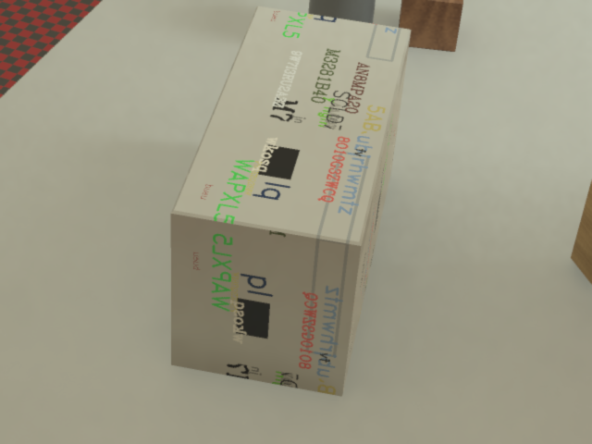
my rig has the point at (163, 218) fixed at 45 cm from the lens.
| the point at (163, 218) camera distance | 45 cm |
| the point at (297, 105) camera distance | 39.8 cm |
